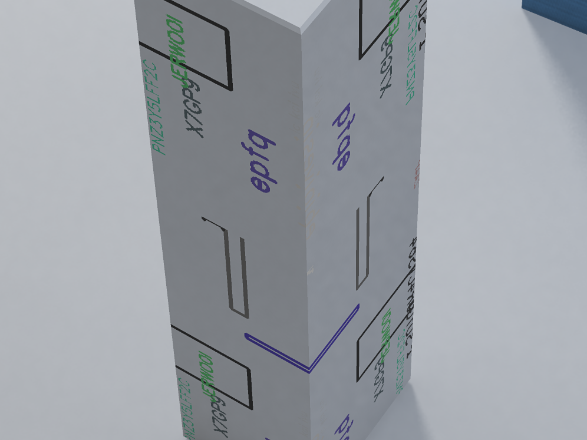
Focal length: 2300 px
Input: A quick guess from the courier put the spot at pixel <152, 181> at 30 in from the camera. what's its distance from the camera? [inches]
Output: 26.2
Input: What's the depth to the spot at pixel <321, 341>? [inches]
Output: 21.3
